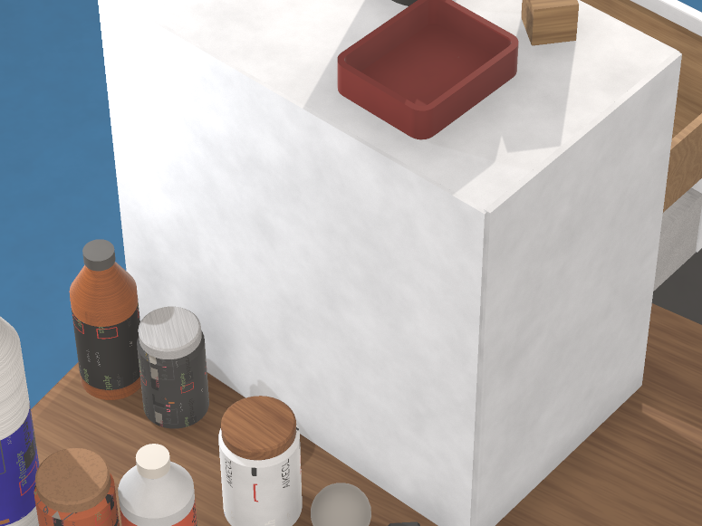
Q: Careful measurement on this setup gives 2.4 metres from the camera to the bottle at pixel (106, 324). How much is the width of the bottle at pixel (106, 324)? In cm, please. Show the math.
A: Depth ~ 240.0 cm (from the question)
Edges: (73, 323), (138, 316)
Apparent span = sqrt((138 - 73)**2 + (323 - 316)**2) = 65 px
Focal length ~ 2300 px
Actual span = depth * apparent span / focal length = 240.0 * 65 / 2300 = 6.8 cm
